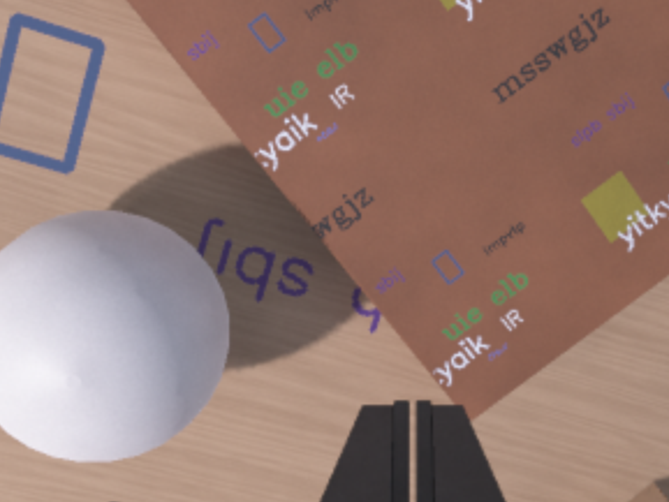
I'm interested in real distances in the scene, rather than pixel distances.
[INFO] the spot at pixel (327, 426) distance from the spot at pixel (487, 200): 9.9 centimetres
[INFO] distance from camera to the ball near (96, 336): 24.2 centimetres
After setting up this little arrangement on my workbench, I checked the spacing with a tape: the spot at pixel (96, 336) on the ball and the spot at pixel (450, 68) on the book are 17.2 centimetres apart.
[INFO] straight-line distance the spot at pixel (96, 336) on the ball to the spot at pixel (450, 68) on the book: 17.2 centimetres
